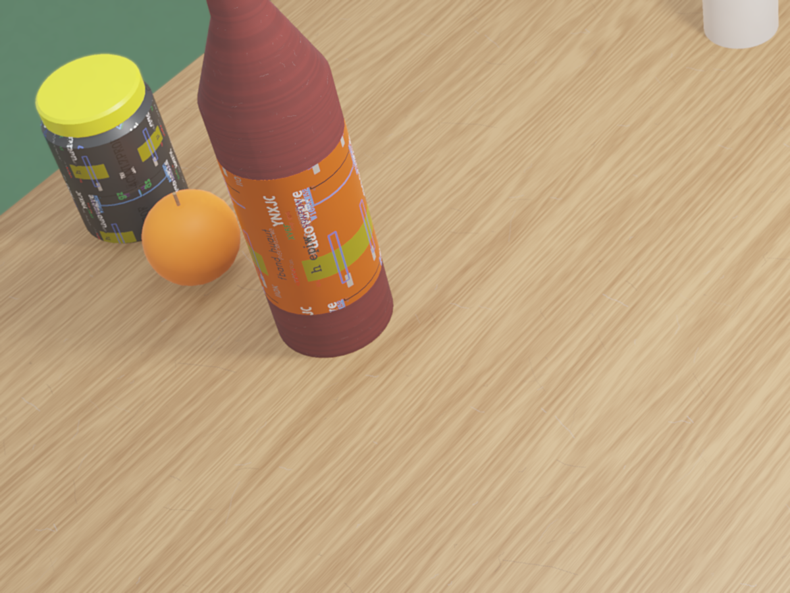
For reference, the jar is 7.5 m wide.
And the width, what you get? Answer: I think there's been a mix-up: it looks like 7.5 centimeters, not 7.5 m.
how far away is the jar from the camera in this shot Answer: 98.7 centimeters
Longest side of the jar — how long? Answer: 11.5 centimeters
